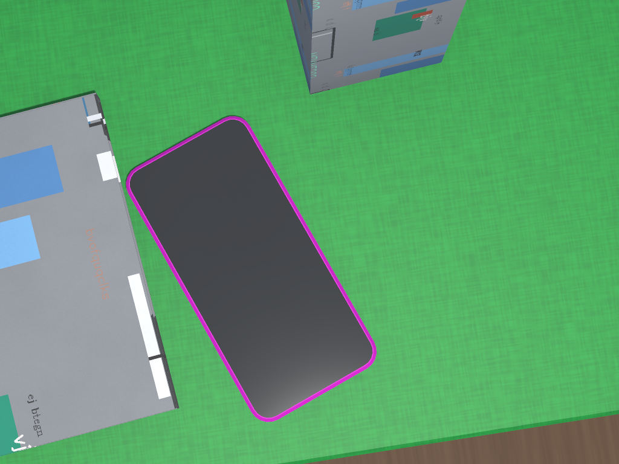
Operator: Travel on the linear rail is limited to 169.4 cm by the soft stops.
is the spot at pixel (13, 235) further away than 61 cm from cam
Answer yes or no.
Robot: yes
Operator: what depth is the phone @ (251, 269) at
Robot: 74.4 cm from the camera.
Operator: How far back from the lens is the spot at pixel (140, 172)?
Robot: Its depth is about 74.9 cm.
